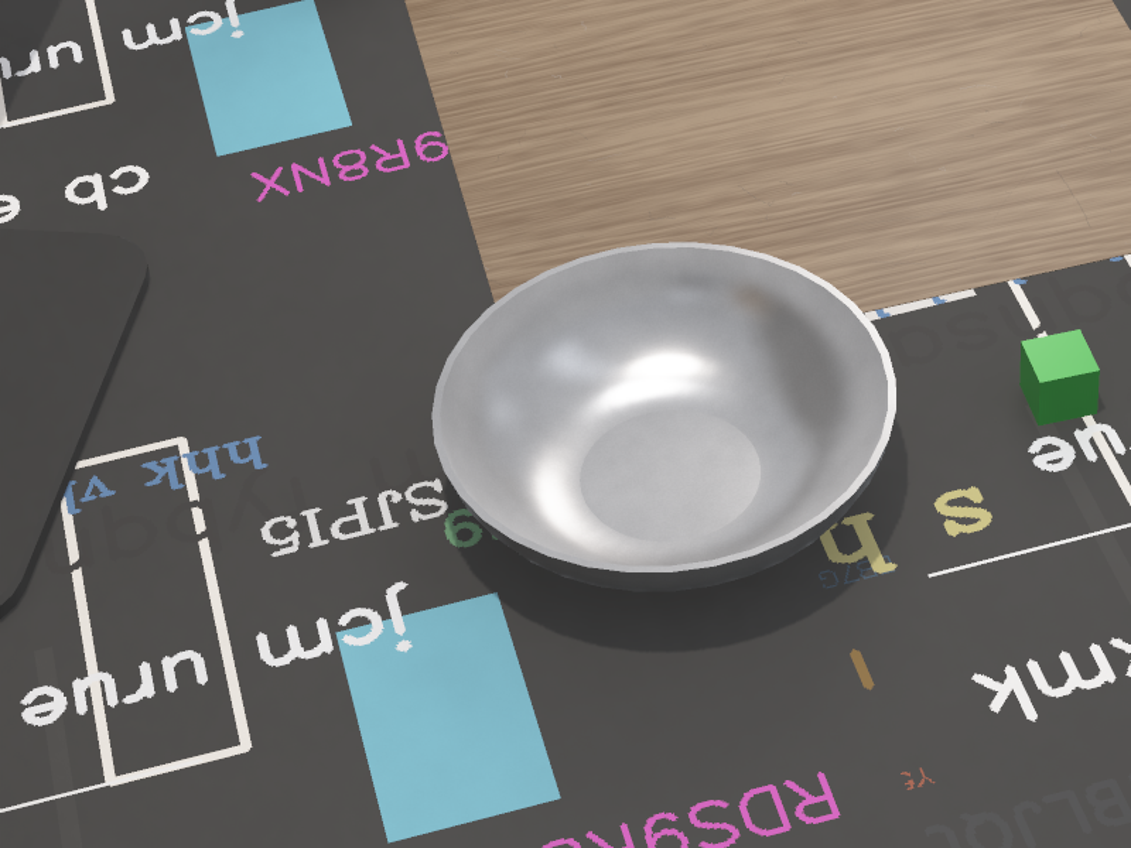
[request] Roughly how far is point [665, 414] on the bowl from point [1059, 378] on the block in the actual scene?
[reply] approximately 6 inches
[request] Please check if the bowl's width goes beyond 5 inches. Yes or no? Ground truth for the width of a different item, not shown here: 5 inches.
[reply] yes
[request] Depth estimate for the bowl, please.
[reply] approximately 42 inches
